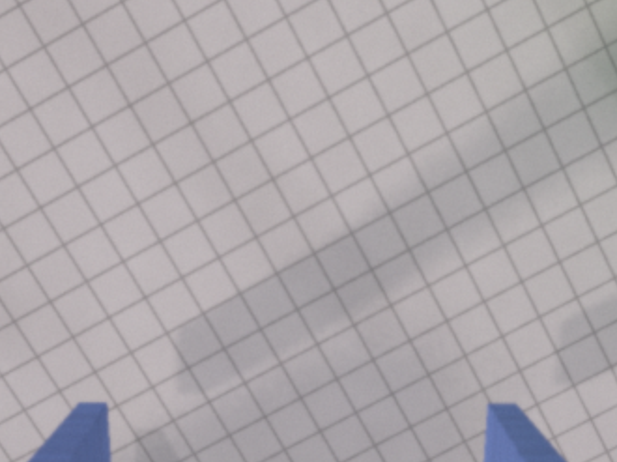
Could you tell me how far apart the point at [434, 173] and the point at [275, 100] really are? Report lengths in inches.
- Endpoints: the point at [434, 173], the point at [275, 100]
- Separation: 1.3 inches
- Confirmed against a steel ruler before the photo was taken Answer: 1.3
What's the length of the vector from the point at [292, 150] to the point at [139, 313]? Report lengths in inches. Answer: 1.7
